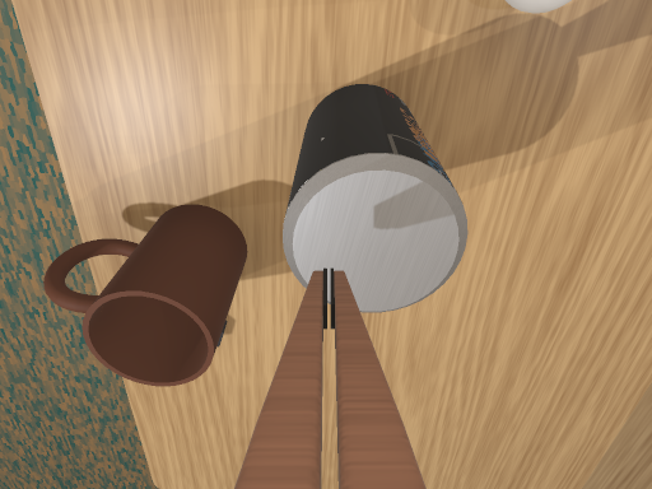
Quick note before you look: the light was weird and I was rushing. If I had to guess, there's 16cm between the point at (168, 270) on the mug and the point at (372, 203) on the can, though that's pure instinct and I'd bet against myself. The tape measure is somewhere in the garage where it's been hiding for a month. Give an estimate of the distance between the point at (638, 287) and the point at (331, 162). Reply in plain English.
As the crow flies, the point at (638, 287) to the point at (331, 162) is 28.2cm.
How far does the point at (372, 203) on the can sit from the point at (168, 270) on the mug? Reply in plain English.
The point at (168, 270) on the mug and the point at (372, 203) on the can are 12.5cm apart.
